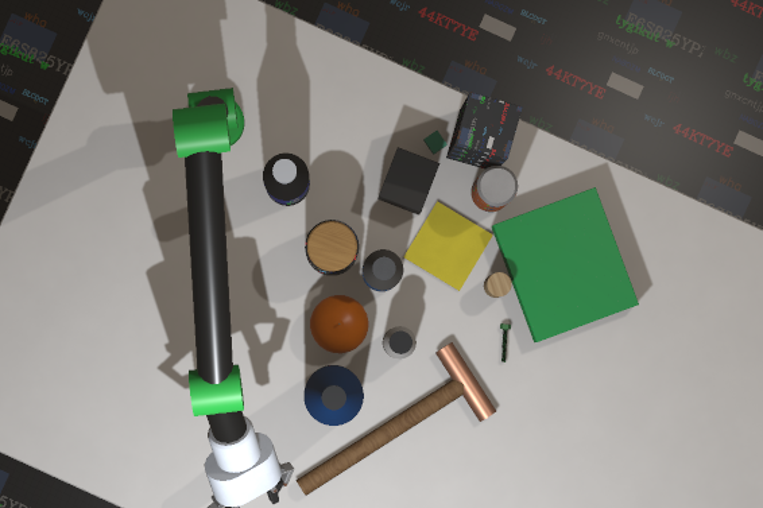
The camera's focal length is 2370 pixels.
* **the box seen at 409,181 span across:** 0.06 m.
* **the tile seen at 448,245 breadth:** 0.08 m.
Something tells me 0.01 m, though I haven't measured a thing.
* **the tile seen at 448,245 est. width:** 0.08 m.
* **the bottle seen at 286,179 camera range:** 2.95 m.
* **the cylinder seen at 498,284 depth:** 3.11 m.
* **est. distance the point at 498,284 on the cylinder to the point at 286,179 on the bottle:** 0.34 m.
